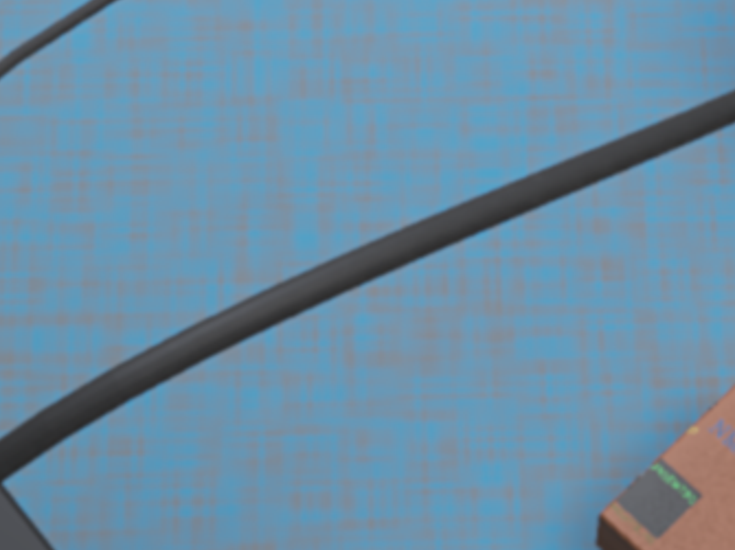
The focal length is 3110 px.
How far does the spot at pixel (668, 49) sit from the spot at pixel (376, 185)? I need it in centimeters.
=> 10.9 centimeters.
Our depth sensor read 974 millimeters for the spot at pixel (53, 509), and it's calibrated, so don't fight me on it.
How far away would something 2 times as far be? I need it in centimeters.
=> 194.8 centimeters.
